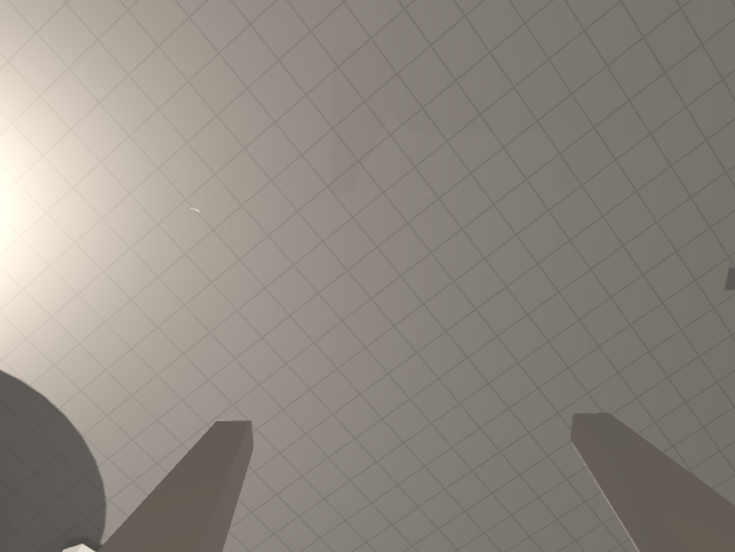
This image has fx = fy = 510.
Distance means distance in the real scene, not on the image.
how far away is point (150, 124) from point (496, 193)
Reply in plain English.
Roughly 12.5 centimeters.
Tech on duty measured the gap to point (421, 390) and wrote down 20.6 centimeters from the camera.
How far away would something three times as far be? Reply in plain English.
That comes to 61.8 centimeters.
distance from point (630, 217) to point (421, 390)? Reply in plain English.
It comes to 10.2 centimeters.
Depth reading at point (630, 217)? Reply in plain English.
The depth is 18.8 centimeters.
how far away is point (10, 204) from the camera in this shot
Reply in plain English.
18.5 centimeters.
